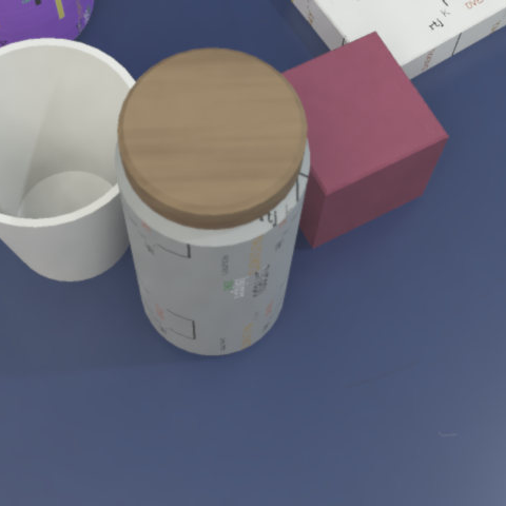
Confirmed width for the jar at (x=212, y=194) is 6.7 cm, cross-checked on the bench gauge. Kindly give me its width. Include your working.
Real size = 6.7 cm, as given
Answer: 6.7 cm
